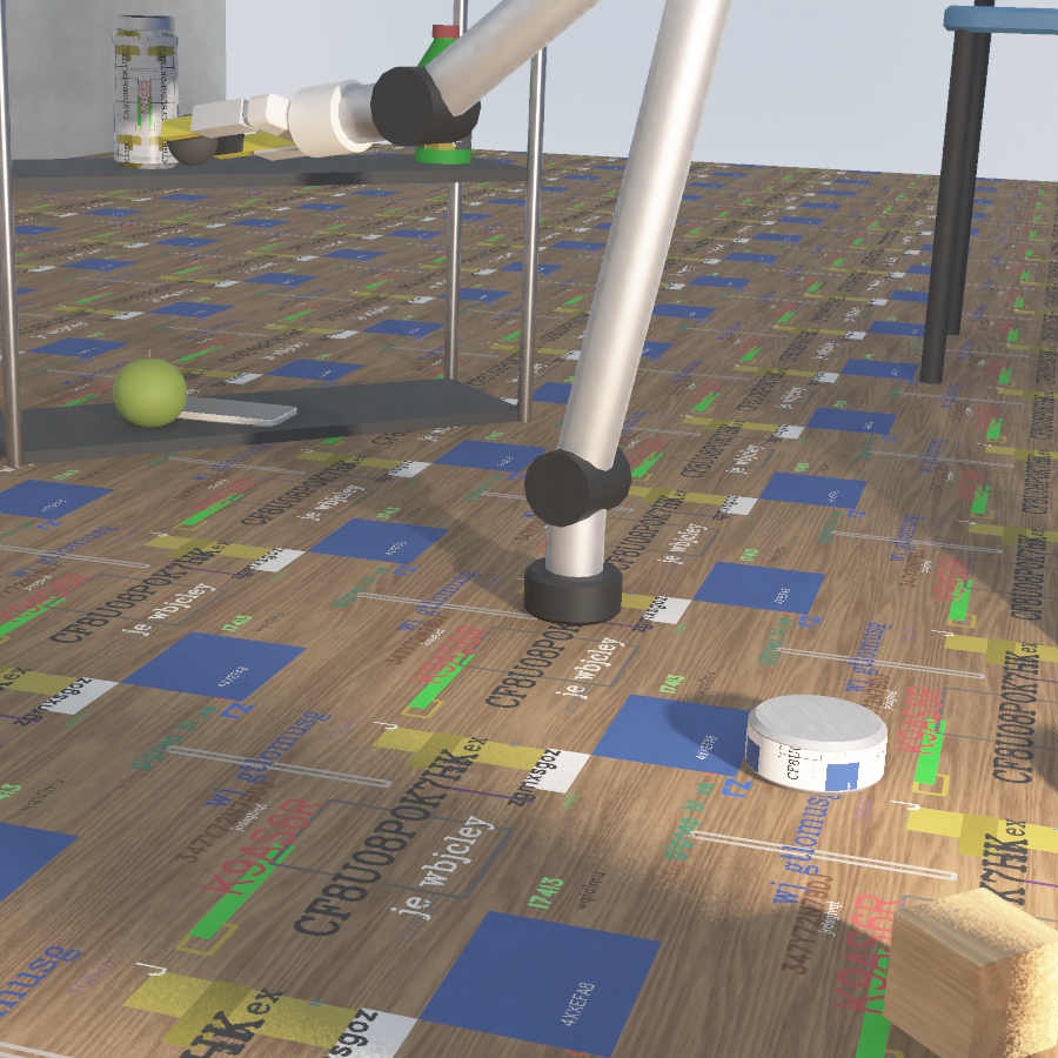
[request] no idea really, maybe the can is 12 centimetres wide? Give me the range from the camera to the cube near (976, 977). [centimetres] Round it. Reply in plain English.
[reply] Roughly 81 centimetres.
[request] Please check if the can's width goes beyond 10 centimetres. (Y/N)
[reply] N
